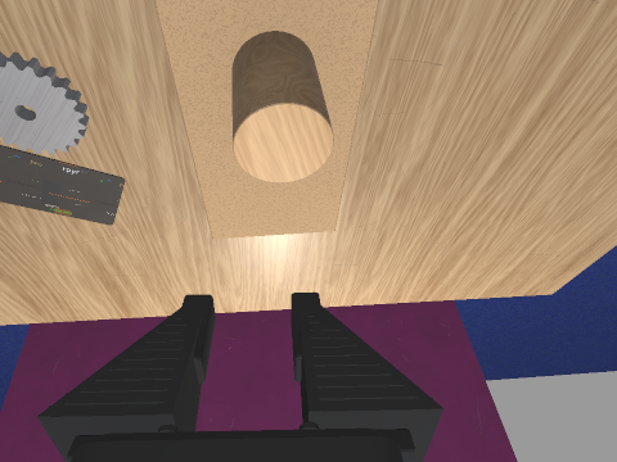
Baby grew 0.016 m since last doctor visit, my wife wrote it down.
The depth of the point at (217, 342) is 0.618 m.
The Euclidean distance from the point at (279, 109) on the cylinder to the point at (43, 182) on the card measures 0.196 m.
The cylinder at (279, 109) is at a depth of 0.124 m.
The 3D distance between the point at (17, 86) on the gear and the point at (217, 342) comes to 0.515 m.
